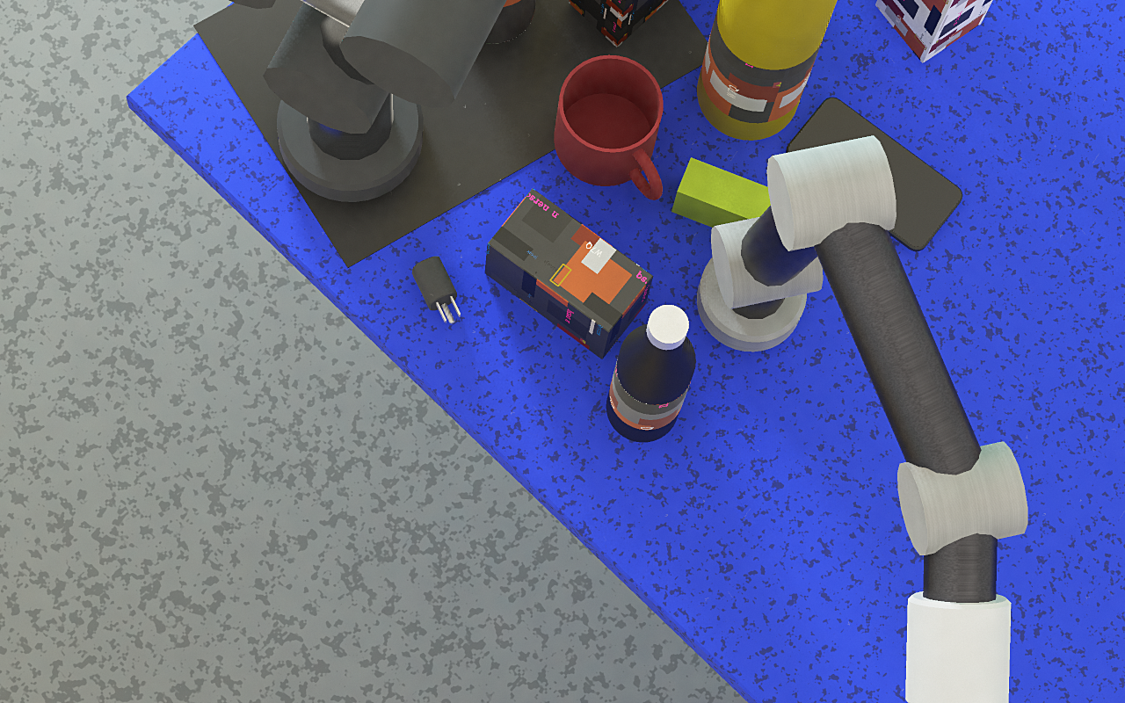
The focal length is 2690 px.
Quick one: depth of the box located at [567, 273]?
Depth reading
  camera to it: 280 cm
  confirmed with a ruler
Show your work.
Distance = 280.0 cm (your figure)
No estimate is needed, so the answer is 280.0 cm.
